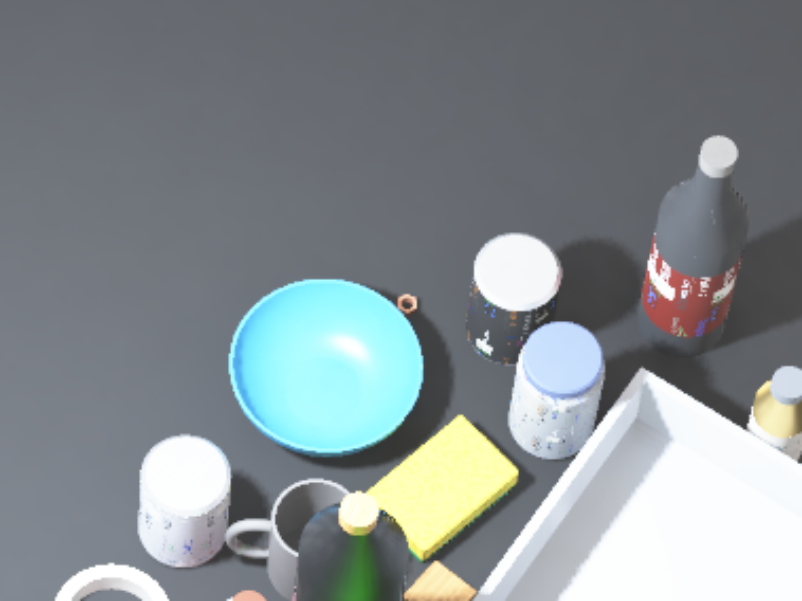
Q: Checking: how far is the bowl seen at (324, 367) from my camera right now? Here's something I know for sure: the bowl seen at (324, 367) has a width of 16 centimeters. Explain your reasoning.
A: Physical span ≈ 16.0 cm (from the question)
Endpoints: (229, 368), (422, 368)
Span in pixels = 422 − 229 = 193 px
Focal length ≈ 5740 px
Distance = focal length × physical span / span in pixels = 5740 × 16.0 / 193 = 475.9 cm
